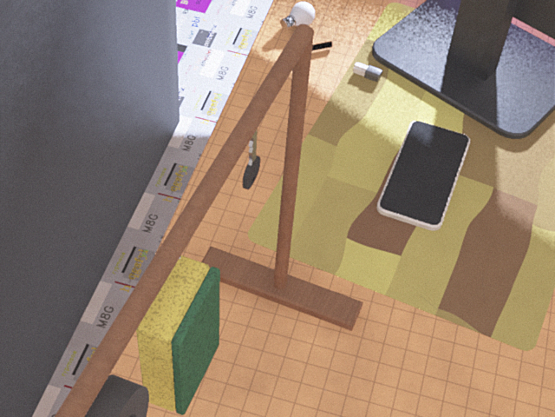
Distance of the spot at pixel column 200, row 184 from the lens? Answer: 56.8 centimetres.
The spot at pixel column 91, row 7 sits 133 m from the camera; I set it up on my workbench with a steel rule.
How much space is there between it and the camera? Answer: That 133 m doesn't fit this picture. I'd estimate 133 centimetres.
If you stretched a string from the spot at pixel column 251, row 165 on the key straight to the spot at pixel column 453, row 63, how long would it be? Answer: 55.3 centimetres.
